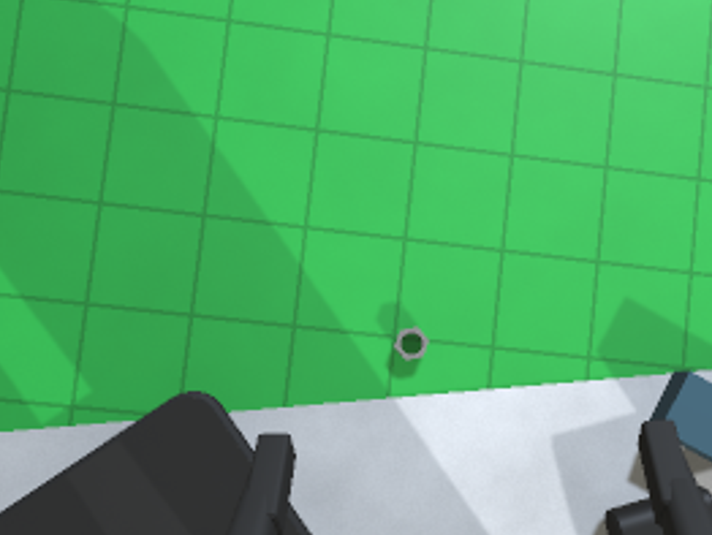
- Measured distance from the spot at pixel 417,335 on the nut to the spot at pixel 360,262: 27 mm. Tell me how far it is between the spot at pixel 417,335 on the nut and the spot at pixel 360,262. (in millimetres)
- It comes to 27 mm.
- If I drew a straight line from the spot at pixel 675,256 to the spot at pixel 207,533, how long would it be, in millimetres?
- I get 156 mm.
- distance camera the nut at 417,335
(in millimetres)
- The camera is 234 mm from the nut at 417,335.
